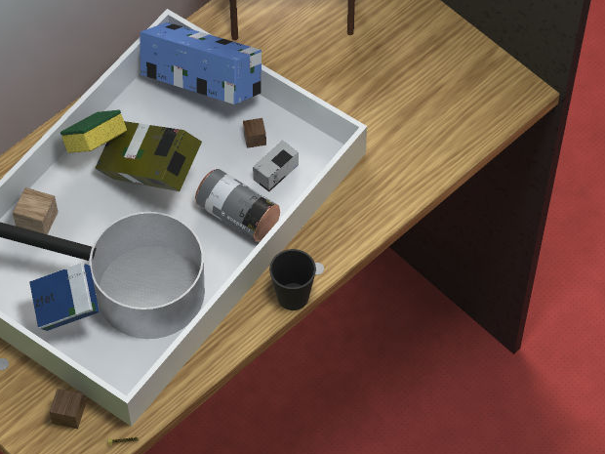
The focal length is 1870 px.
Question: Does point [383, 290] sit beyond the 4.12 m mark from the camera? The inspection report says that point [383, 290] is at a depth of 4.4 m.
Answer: yes

